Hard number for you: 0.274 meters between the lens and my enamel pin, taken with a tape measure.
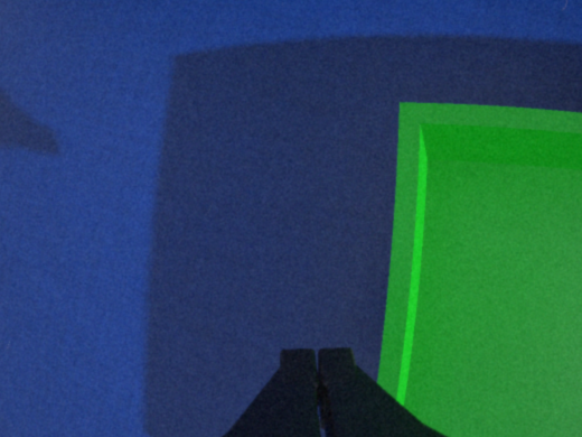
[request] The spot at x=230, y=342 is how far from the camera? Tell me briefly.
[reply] Approximately 0.239 meters.
